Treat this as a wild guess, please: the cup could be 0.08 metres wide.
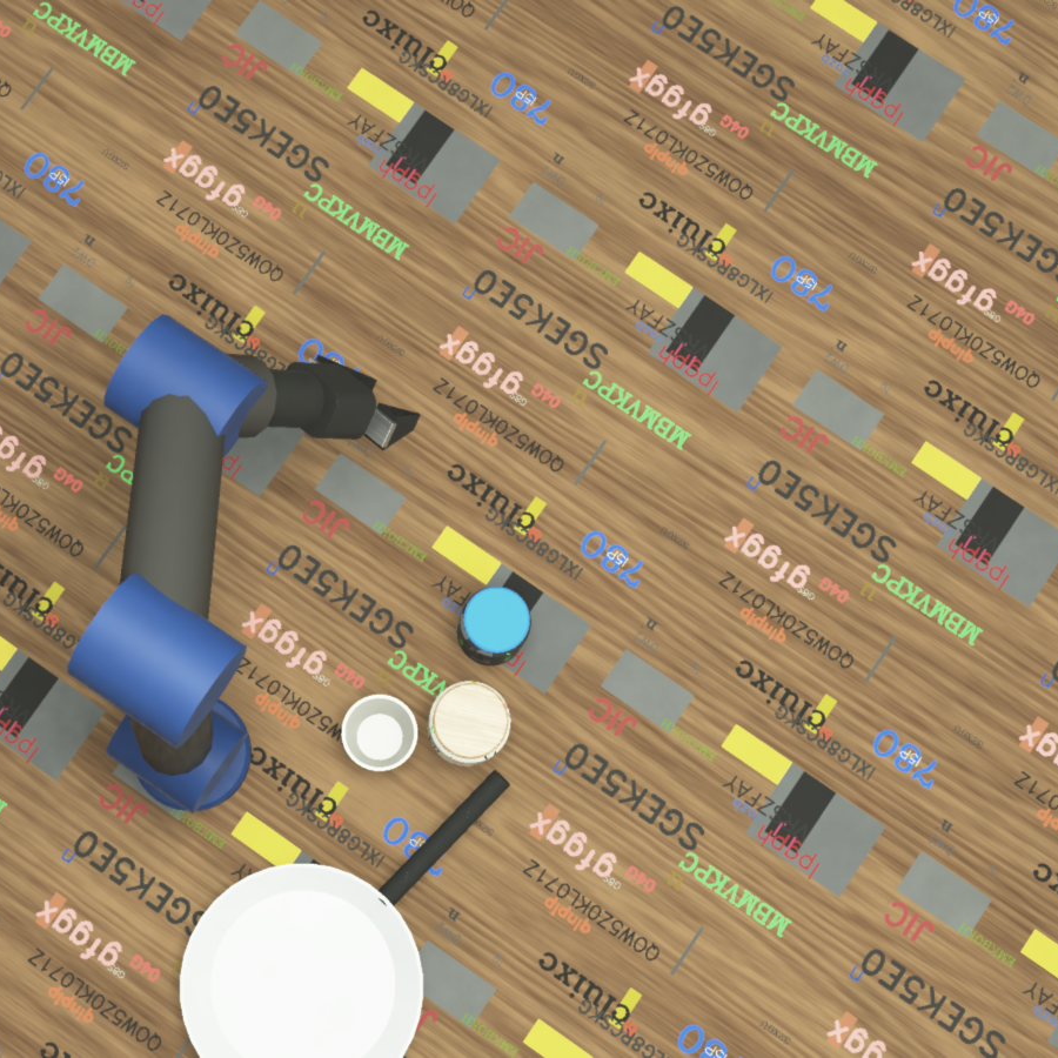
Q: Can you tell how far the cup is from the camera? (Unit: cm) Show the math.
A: Real size ≈ 7.4 cm
Edge pixels: (342, 732), (416, 732)
Size in pixels = 416 - 342 = 74 px
Focal length ≈ 2070 px
Distance = focal length · real size / size in pixels = 2070 · 7.4 / 74 = 207.0 cm
